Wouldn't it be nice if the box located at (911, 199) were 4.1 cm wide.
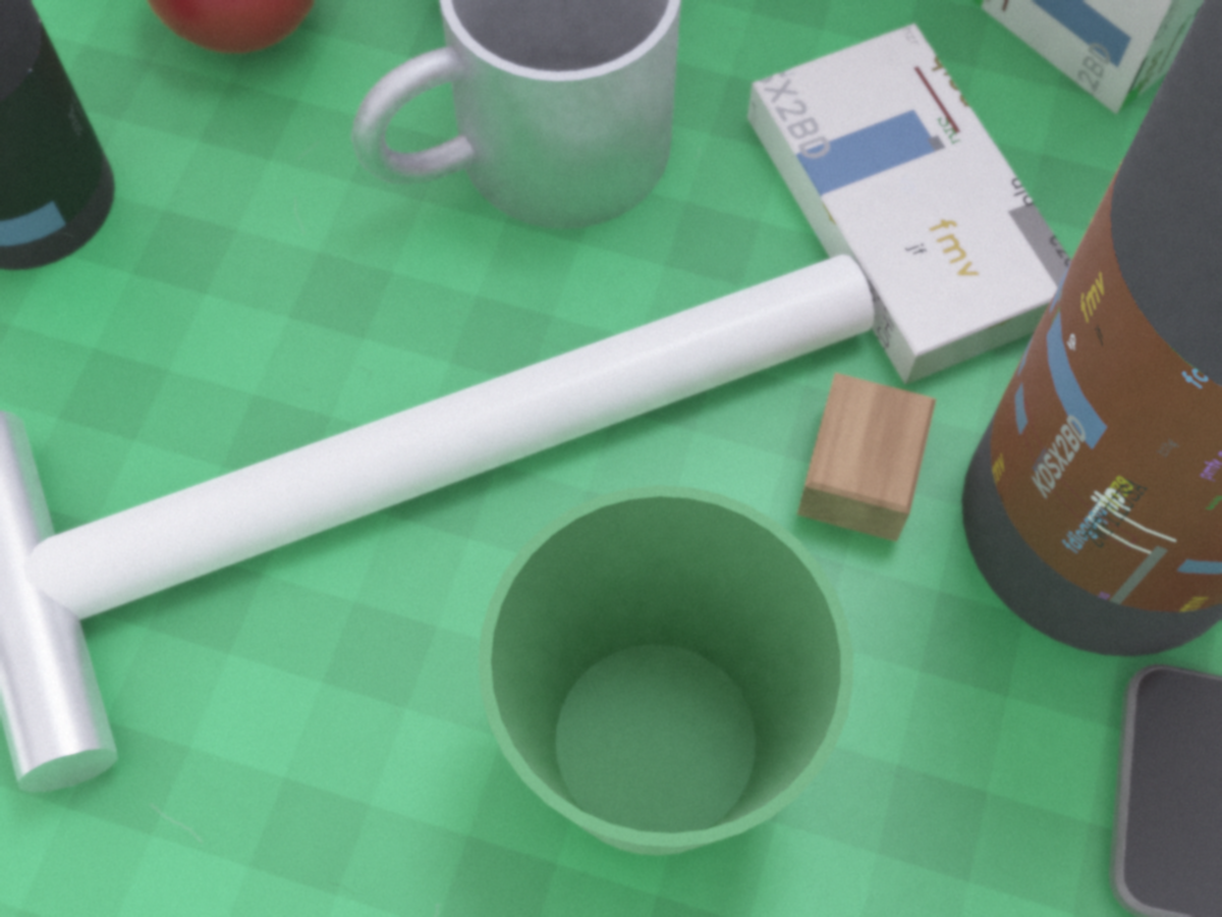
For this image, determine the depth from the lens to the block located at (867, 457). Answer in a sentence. I'd say 46.1 cm.
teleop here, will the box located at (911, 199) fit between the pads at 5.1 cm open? no
